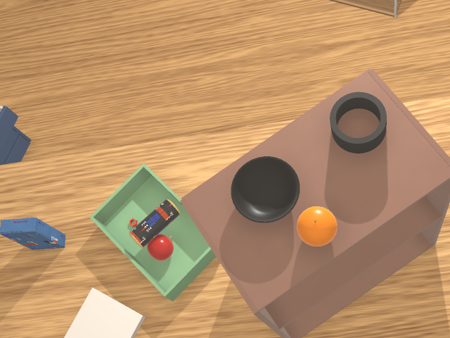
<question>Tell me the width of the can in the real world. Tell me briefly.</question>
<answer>Around 0.05 metres across.</answer>
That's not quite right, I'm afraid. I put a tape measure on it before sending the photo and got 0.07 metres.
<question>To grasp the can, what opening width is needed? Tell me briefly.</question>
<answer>0.07 metres wide.</answer>
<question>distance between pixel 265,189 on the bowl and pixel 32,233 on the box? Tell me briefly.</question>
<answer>Straight line: 1.03 metres.</answer>
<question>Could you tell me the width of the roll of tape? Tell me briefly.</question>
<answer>0.13 metres wide.</answer>
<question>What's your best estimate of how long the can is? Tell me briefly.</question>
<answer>0.18 metres.</answer>
